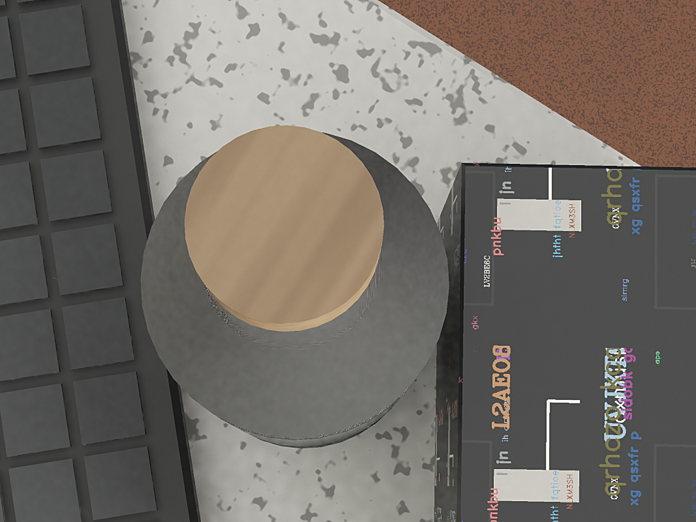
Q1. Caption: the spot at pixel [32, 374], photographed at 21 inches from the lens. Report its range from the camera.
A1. 21 inches

